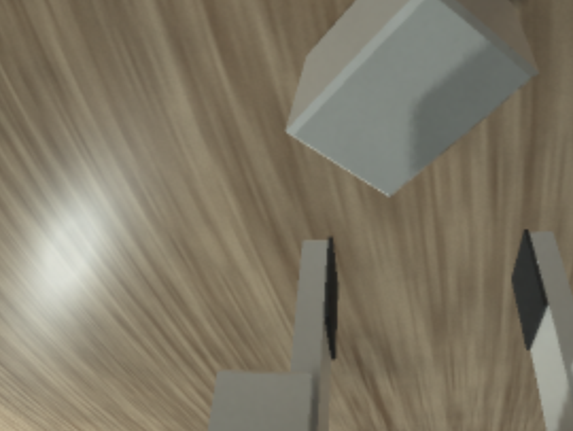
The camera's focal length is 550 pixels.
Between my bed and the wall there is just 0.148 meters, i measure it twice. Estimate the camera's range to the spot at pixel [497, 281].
0.178 meters.
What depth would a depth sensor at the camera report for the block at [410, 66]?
0.089 meters.
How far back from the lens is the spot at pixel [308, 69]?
0.116 meters.
